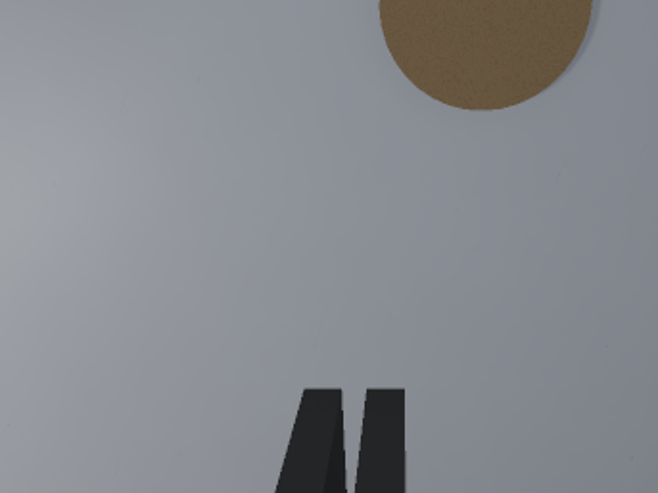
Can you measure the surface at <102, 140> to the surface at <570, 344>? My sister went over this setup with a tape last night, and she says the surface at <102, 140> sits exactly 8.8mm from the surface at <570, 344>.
That 8.8mm doesn't fit this picture. I'd estimate 268mm.
